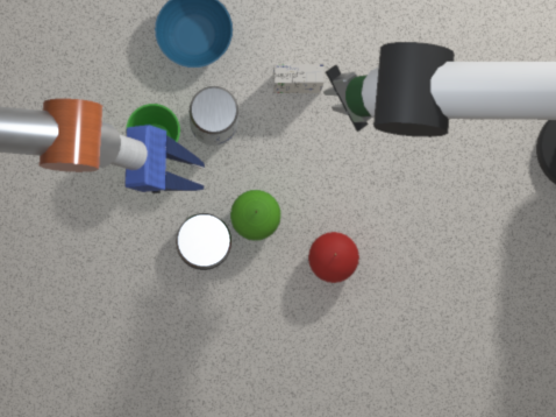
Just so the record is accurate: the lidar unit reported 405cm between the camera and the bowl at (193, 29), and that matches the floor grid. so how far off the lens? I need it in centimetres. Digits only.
405
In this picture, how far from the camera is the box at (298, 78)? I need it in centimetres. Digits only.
394
